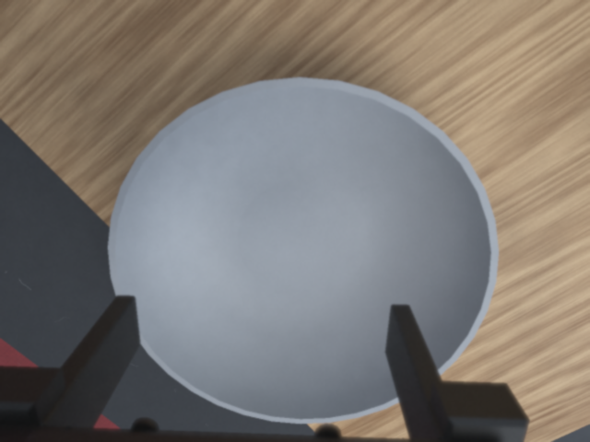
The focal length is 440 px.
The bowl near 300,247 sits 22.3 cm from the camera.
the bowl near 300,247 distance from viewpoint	22.3 cm
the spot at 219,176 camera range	20.5 cm
